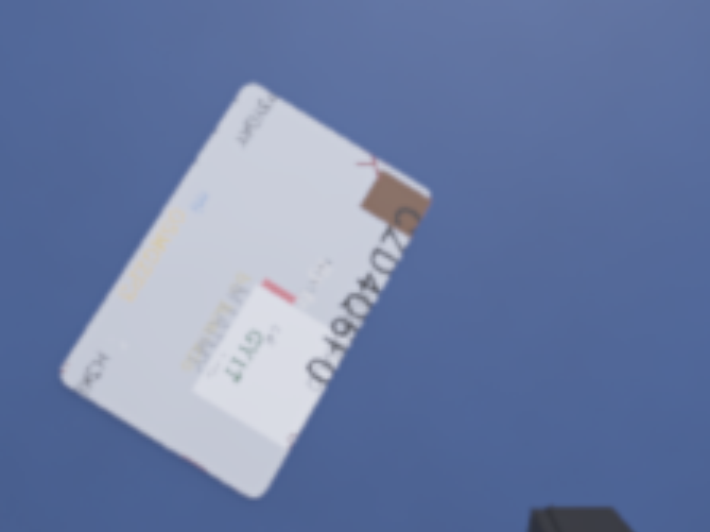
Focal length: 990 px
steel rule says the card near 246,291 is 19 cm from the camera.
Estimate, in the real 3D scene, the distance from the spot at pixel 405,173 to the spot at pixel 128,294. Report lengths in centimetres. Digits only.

6

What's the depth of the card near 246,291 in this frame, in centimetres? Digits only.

19

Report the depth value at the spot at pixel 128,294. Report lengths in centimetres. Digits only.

18

